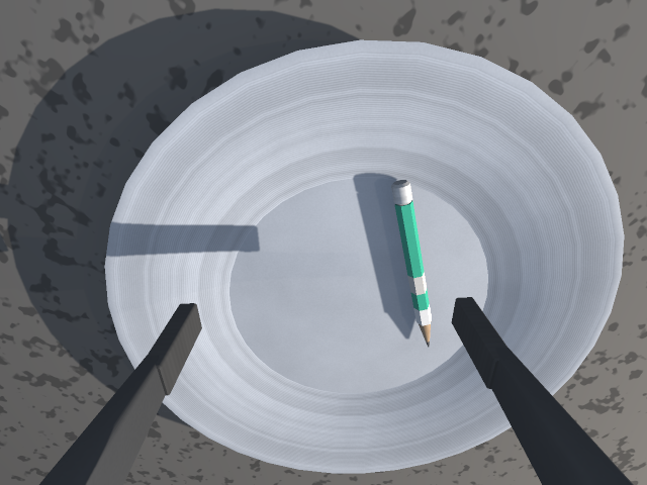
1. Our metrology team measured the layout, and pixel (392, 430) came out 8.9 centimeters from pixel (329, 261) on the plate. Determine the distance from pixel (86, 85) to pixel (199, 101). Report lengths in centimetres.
About 4.1 centimeters
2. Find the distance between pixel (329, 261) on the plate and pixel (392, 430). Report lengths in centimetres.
8.9 centimeters
